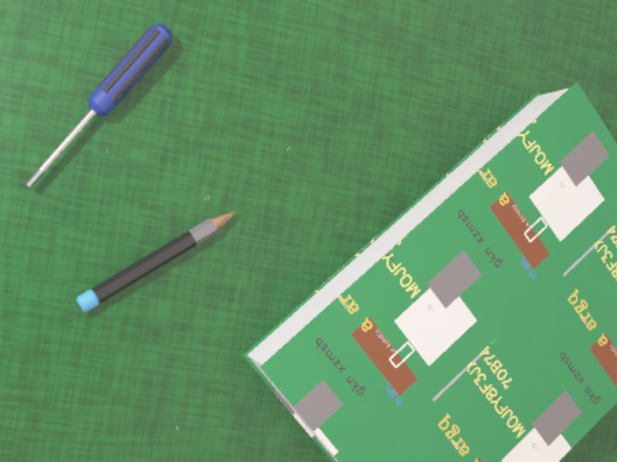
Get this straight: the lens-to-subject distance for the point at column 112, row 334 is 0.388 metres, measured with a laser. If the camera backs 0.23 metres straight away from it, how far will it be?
0.618 metres

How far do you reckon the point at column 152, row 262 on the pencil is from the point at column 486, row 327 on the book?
0.184 metres

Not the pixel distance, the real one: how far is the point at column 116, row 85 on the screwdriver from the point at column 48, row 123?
0.04 metres

